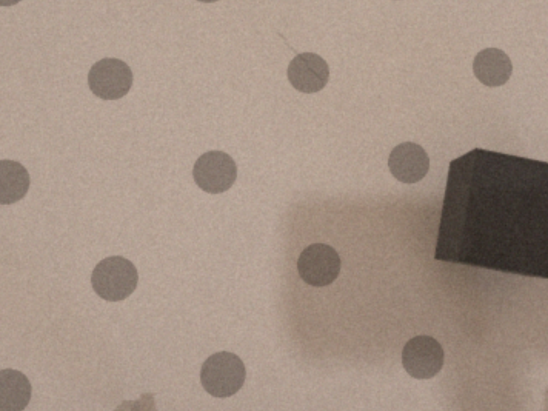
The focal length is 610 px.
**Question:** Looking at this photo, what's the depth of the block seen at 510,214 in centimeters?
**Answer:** roughly 11.8 centimeters

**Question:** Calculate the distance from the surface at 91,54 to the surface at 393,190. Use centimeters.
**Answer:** roughly 7.7 centimeters

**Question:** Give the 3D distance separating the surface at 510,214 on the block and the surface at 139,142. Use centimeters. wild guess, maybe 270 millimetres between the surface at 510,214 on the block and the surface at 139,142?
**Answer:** roughly 8.5 centimeters

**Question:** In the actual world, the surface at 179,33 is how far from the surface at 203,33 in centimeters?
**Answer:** roughly 0.6 centimeters

